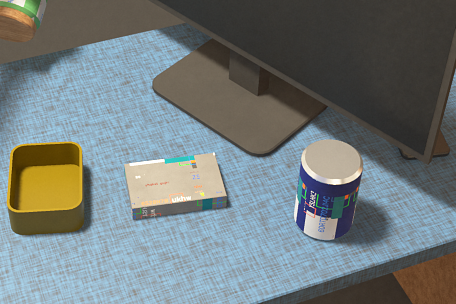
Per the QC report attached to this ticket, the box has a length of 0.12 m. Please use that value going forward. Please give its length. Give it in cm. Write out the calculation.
Physical span = 12.0 cm (as stated)
So the length is 12.0 cm.
